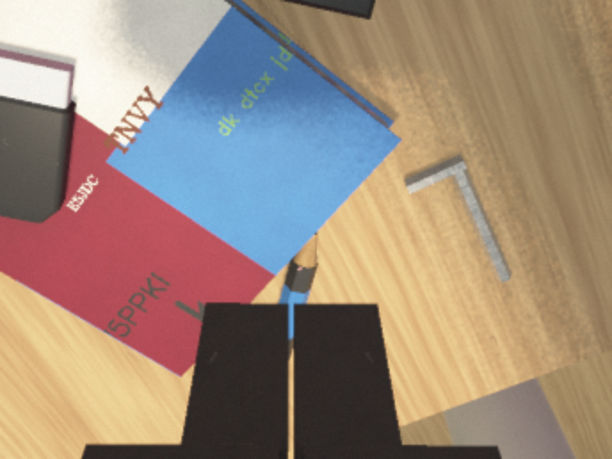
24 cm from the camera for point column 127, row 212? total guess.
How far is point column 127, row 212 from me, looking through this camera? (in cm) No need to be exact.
The depth is 23 cm.
